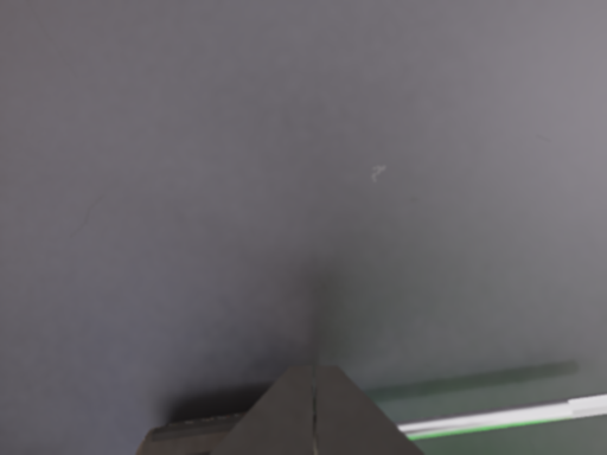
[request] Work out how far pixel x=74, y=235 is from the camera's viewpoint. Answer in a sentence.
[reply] The depth is 4.4 inches.
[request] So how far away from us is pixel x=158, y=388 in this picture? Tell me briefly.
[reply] Looks like 5.1 inches.
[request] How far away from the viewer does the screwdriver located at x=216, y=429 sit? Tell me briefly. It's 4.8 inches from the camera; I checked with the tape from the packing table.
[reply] 4.8 inches from the camera.
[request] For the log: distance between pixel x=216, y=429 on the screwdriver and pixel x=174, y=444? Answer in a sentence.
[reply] It comes to 0.4 inches.
